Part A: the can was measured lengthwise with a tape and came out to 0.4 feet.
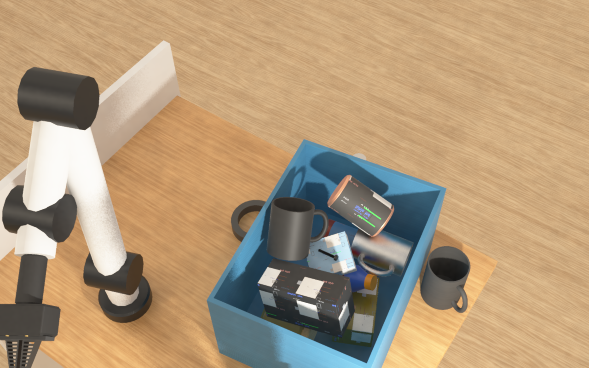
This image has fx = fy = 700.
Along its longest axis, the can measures 0.4 feet.
